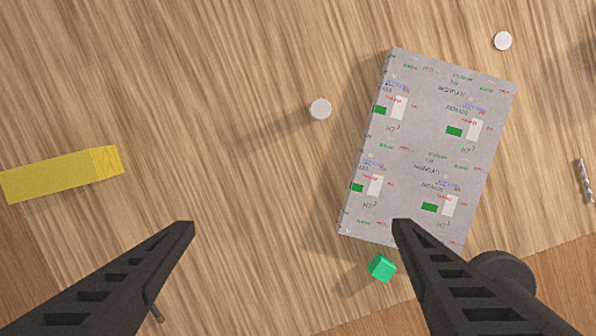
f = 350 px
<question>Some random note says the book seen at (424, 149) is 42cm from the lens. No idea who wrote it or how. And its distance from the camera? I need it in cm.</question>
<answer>38.4cm</answer>
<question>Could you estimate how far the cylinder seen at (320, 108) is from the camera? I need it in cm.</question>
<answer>35.8cm</answer>
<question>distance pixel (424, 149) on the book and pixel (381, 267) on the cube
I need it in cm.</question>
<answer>14.5cm</answer>
